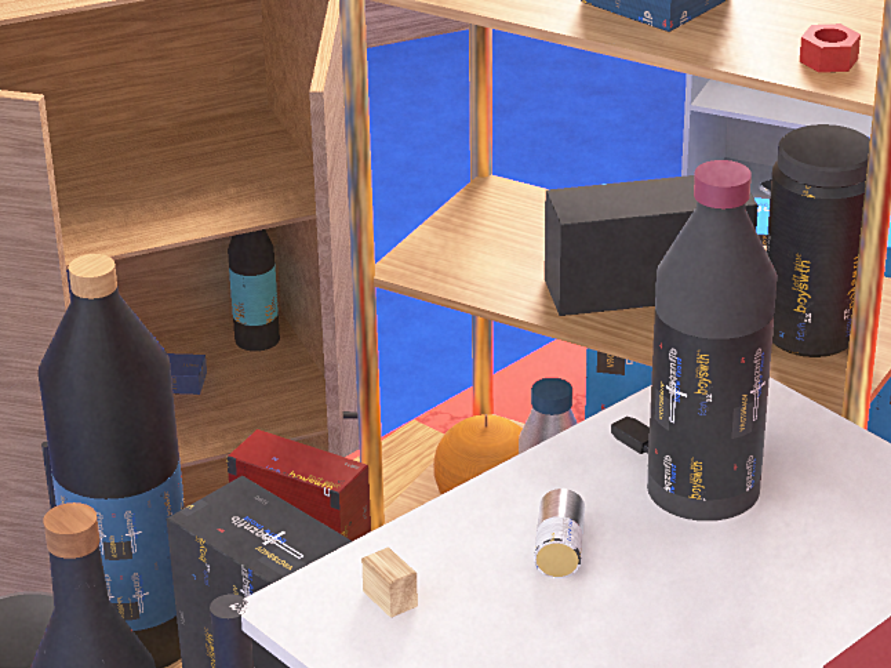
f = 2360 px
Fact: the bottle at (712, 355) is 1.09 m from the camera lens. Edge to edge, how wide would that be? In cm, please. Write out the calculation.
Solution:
Depth = 109.0 cm, as given
Edge pixels: (654, 336), (771, 344)
Span in pixels = √((771 − 654)² + (344 − 336)²) = 117 px
Actual span = depth × span in pixels / focal length = 109.0 × 117 / 2360 = 5.4 cm
